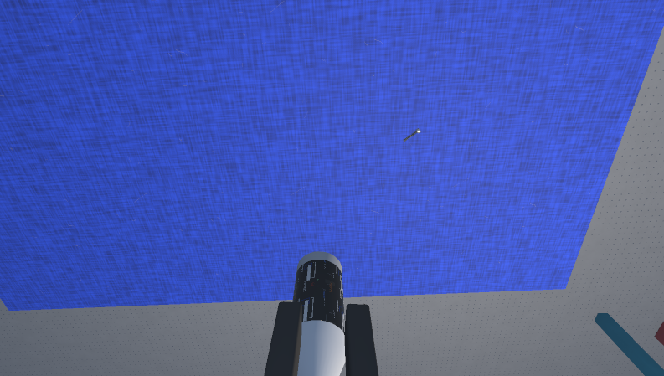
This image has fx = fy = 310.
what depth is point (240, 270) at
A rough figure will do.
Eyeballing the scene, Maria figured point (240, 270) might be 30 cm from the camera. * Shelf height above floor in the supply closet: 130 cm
39 cm.
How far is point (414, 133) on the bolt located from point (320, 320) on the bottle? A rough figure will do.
20 cm.
